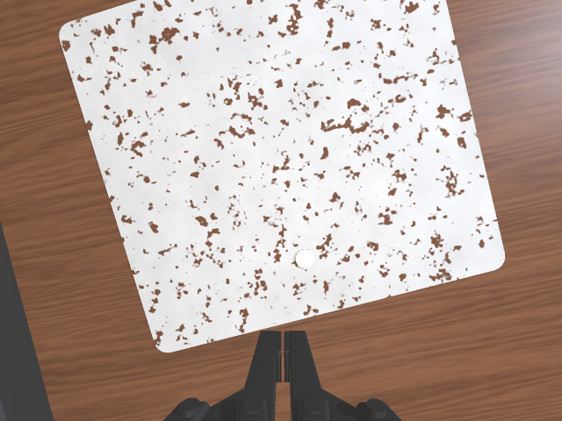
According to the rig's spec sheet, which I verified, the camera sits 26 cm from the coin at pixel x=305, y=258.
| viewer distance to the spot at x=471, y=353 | 26 cm. |
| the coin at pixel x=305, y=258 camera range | 26 cm. |
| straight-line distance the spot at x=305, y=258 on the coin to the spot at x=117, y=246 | 18 cm. |
